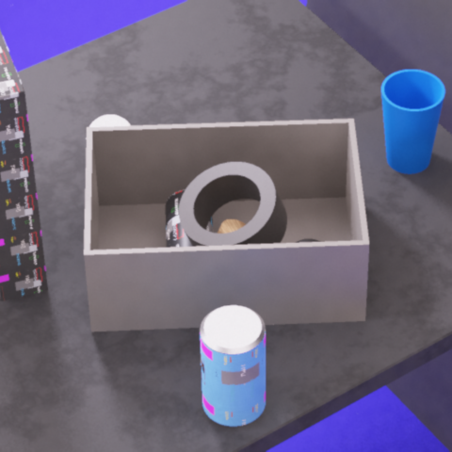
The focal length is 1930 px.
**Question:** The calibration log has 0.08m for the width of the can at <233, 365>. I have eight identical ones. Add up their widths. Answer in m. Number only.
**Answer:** 0.64

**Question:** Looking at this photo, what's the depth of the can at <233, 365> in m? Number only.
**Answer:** 2.42

